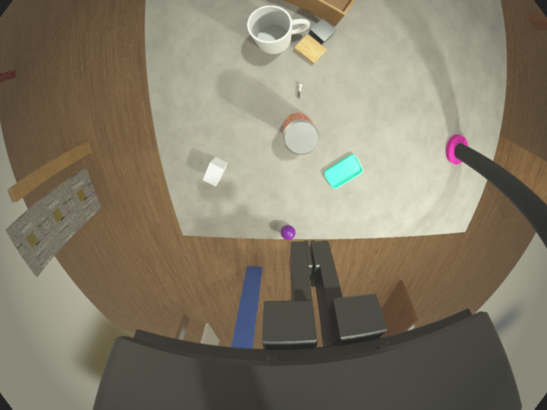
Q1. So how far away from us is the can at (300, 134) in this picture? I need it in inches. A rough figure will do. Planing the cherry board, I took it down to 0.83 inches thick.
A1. 13 inches

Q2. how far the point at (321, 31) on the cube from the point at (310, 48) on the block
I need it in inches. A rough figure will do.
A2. 2 inches

